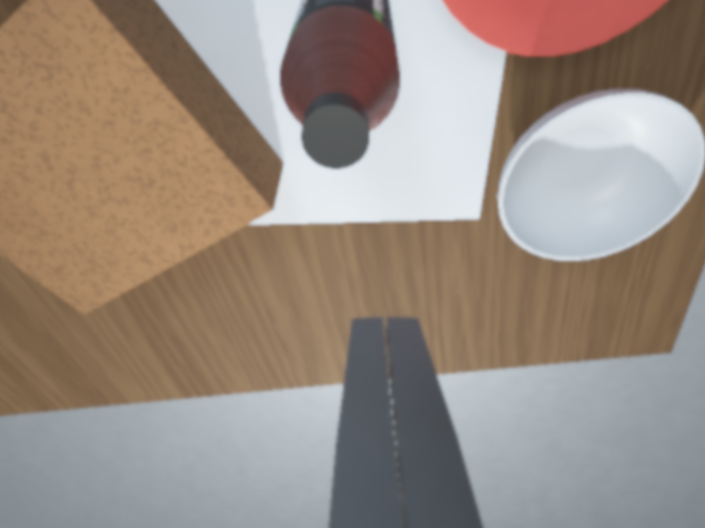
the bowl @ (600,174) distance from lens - 452 mm
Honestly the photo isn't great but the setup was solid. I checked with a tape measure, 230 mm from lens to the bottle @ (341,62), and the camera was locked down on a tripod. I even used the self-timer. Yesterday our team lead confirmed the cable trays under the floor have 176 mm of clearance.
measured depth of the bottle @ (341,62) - 230 mm
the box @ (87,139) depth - 355 mm
